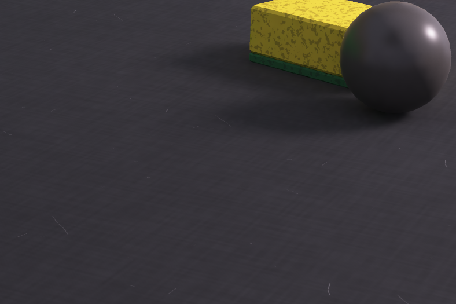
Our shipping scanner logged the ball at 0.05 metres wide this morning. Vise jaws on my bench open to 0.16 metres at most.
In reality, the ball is 0.05 metres wide.
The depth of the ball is 0.568 metres.
